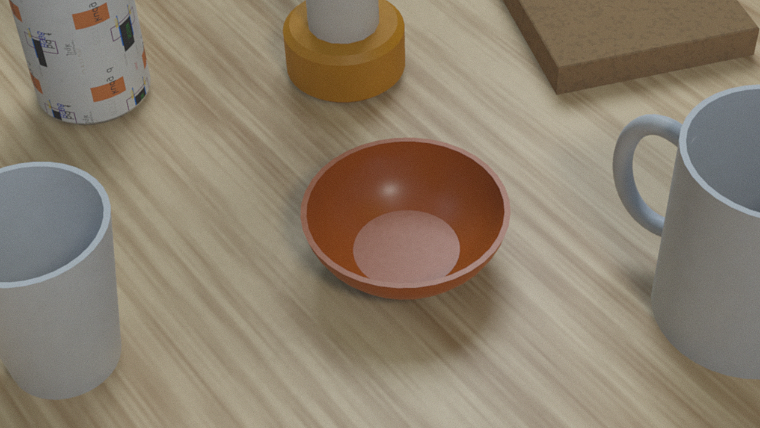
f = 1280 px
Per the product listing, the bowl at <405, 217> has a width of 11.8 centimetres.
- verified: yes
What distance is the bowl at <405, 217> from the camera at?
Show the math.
True size = 11.8 cm, as given
Opposite edges: (300, 218), (509, 218)
Size in pixels = 509 - 300 = 209 px
Depth = focal length × true size / size in pixels = 1280 × 11.8 / 209 = 72.3 cm
